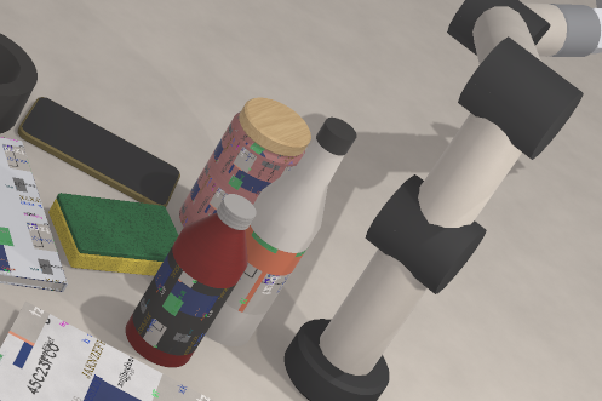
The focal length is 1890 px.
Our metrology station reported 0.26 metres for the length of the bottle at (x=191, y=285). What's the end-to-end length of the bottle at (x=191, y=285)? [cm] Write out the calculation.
Actual size = 26.0 cm (from the question)
There's nothing to calculate: the length is 26.0 cm.
